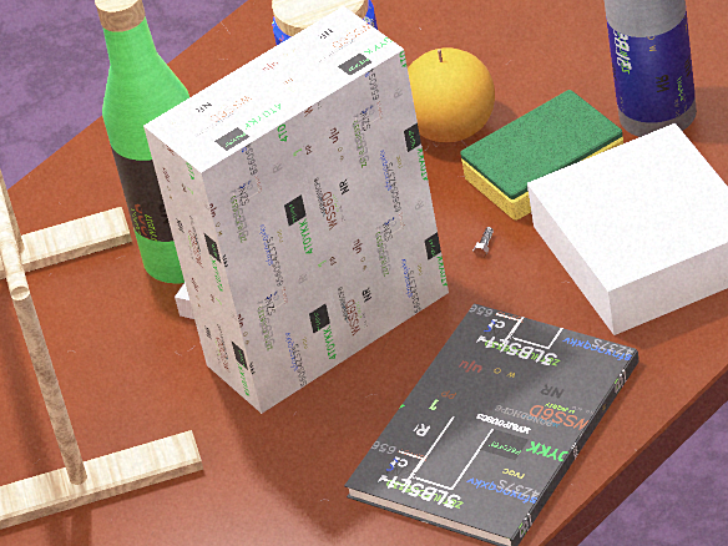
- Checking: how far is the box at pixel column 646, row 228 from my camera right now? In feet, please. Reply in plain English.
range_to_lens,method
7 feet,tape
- Seen from the camera, the box at pixel column 646, row 228 lies at a depth of 7 feet.
